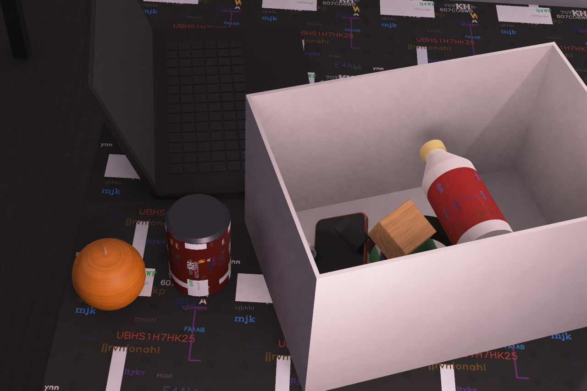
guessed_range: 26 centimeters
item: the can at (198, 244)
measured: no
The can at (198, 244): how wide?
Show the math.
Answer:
Depth ~ 110.4 cm
Opposite edges: (167, 245), (230, 244)
Size in the image = sqrt((230 - 167)**2 + (245 - 244)**2) = 63 px
Focal length ~ 970 px
Physical size = depth * size in the image / focal length = 110.4 * 63 / 970 = 7.2 cm
